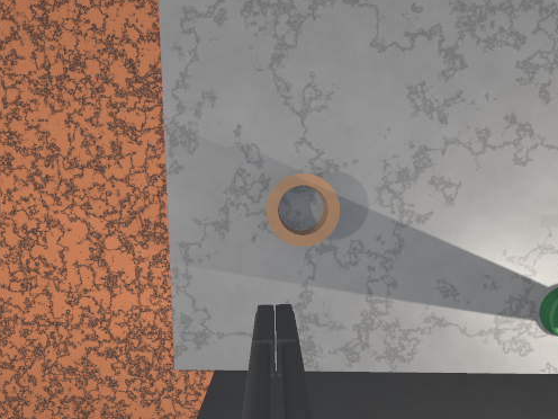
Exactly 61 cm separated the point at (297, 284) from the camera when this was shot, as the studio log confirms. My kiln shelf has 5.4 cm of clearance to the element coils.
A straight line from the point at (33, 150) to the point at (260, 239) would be 201.9 cm long.
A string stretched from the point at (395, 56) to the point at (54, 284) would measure 236.5 cm.
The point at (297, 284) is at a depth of 61 cm.
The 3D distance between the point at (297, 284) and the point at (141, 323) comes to 169.7 cm.
